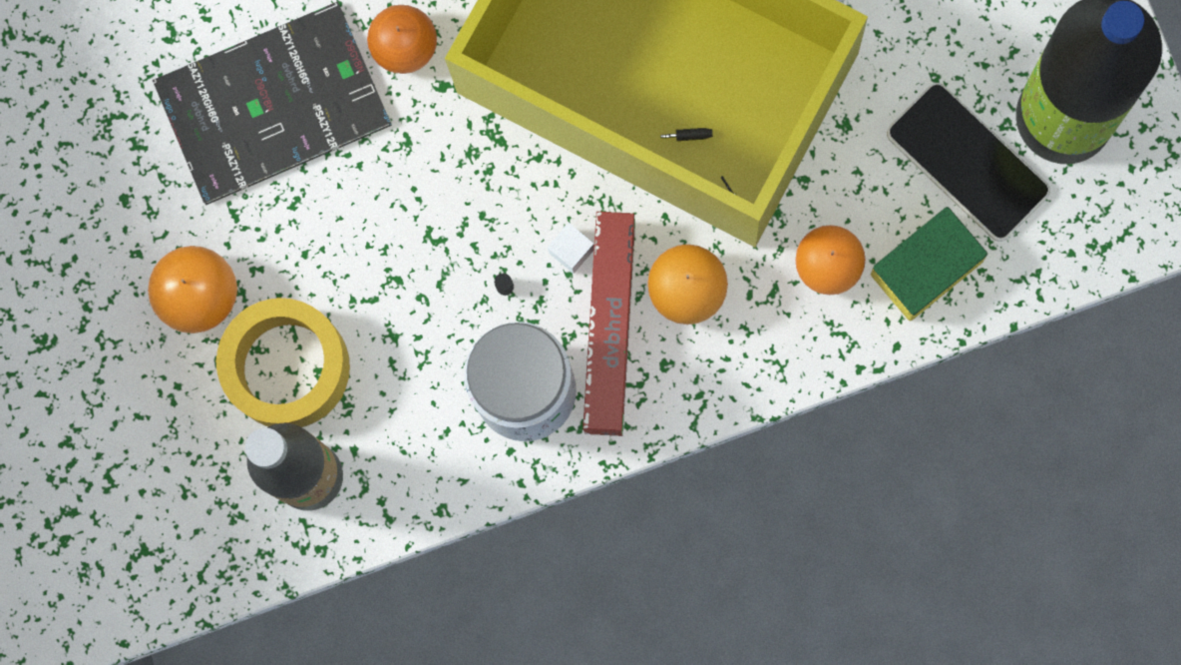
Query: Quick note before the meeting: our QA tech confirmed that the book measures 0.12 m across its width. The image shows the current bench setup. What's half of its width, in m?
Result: 0.06 m
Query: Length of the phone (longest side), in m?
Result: 0.14 m
